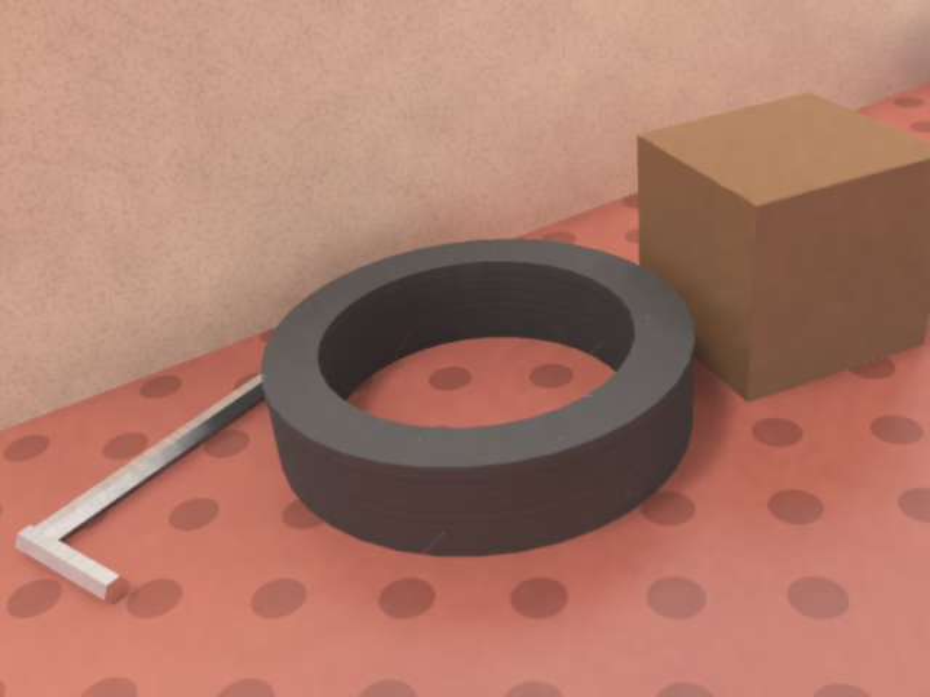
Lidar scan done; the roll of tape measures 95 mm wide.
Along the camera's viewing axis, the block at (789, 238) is 246 mm out.
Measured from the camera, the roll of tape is 216 mm away.
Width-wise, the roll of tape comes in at 95 mm.
